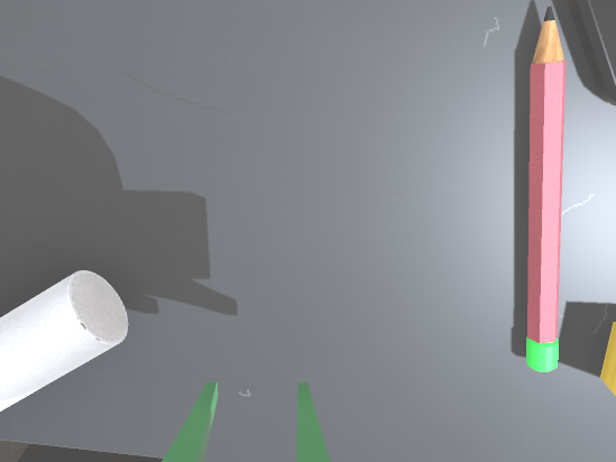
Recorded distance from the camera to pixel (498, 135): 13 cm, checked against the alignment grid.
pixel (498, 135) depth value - 13 cm
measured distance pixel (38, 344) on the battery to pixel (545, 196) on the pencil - 11.9 cm
